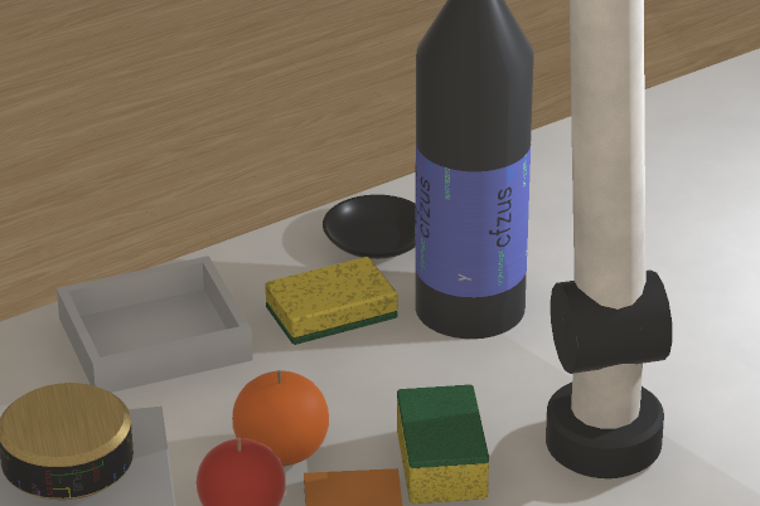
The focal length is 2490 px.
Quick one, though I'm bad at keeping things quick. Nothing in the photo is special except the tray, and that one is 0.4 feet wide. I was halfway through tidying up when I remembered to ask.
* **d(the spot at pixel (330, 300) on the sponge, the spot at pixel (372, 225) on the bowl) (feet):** 0.4
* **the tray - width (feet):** 0.4
